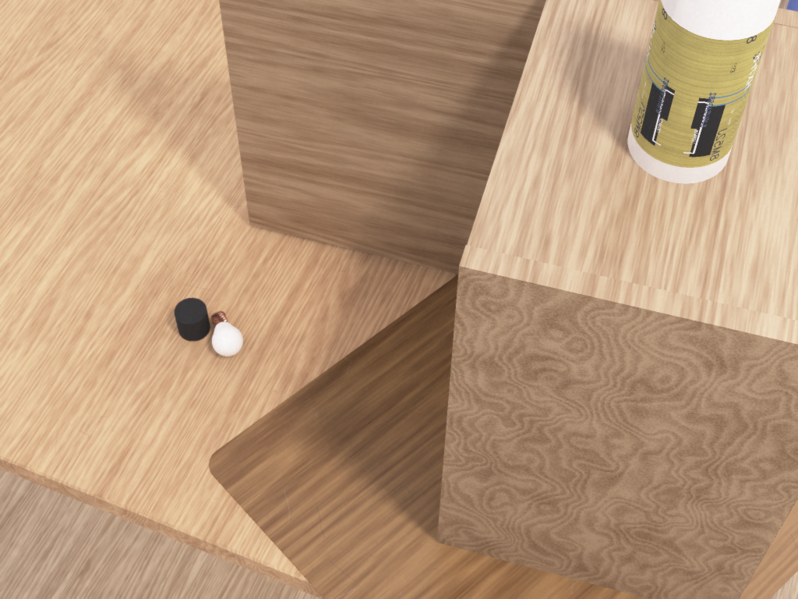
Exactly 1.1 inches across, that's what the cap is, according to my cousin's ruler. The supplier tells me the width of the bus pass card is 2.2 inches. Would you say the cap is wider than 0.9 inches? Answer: Yes
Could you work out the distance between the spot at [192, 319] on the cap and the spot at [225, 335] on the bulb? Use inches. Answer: Approx. 1.4 inches
